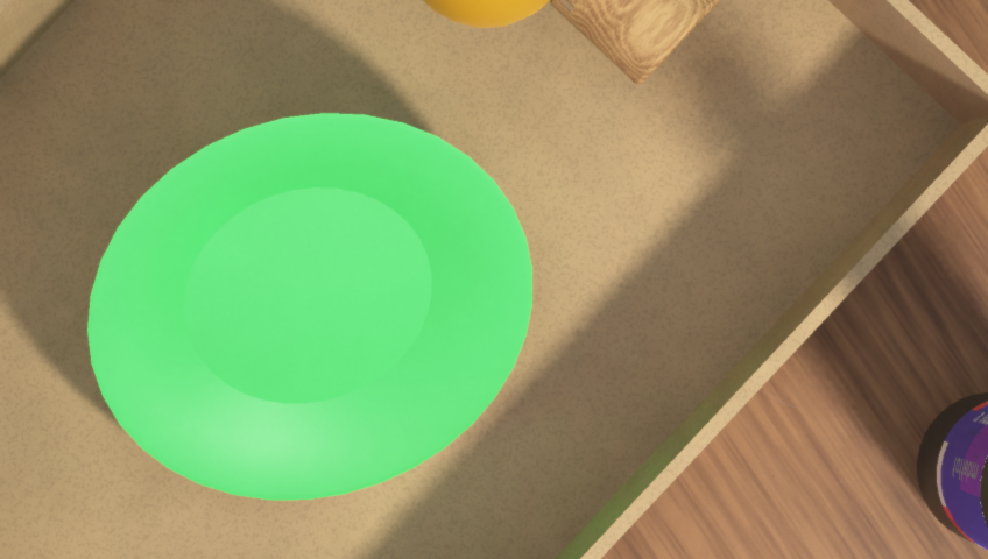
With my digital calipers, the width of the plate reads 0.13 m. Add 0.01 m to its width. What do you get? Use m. That comes to 0.14 m.
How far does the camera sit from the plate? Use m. The camera is 0.659 m from the plate.
